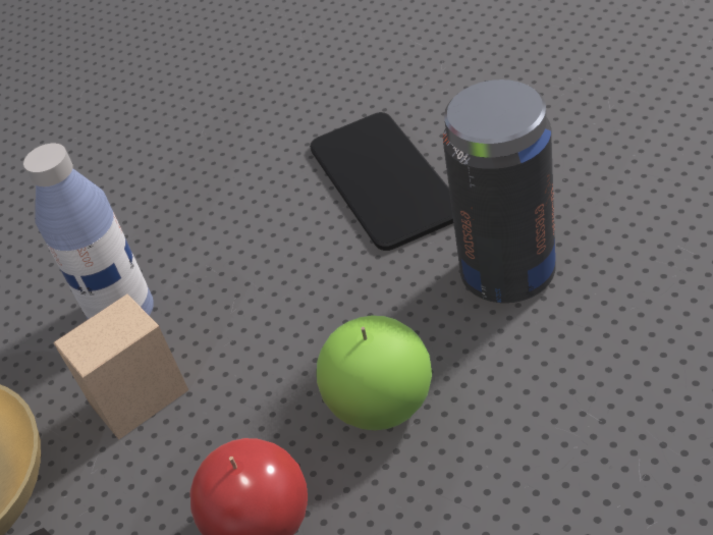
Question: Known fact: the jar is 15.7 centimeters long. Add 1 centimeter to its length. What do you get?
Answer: 16.7 centimeters

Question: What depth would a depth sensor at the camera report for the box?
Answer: About 68.1 centimeters

